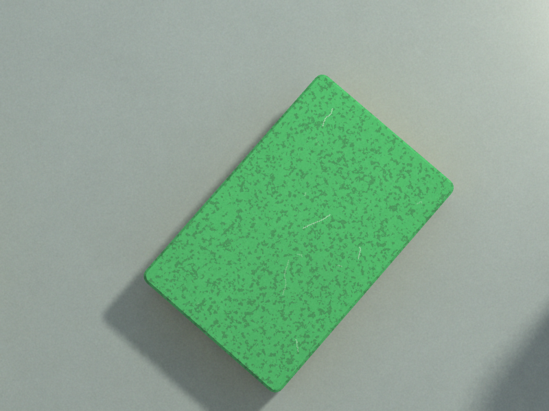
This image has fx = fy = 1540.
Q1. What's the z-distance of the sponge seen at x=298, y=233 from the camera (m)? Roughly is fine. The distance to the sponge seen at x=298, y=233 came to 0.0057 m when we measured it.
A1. About 0.61 m, going by the photo. Is 0.0057 m a typo?

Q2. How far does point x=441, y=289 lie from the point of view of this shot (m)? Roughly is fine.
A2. That's 0.64 m.

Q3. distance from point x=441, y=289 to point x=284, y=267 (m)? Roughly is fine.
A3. roughly 0.07 m

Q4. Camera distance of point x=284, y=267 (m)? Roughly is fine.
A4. Close to 0.61 m.

